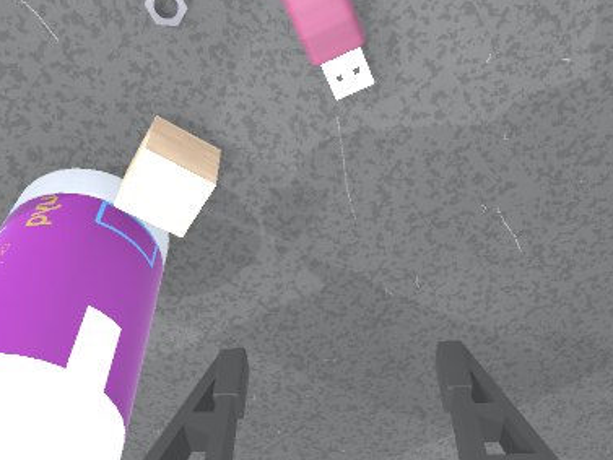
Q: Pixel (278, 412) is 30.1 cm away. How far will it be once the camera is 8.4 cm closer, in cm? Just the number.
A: 21.7
